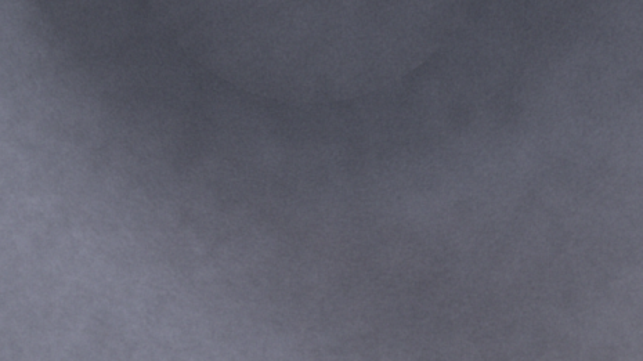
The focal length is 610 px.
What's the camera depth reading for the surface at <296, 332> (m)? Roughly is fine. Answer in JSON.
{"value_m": 0.06}
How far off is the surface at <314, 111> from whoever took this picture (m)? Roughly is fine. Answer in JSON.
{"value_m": 0.13}
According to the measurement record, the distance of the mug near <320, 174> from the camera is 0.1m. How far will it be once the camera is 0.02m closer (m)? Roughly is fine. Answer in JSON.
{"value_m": 0.08}
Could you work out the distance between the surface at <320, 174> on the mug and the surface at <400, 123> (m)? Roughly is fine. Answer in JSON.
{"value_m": 0.02}
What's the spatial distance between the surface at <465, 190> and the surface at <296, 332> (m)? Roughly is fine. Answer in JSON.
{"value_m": 0.03}
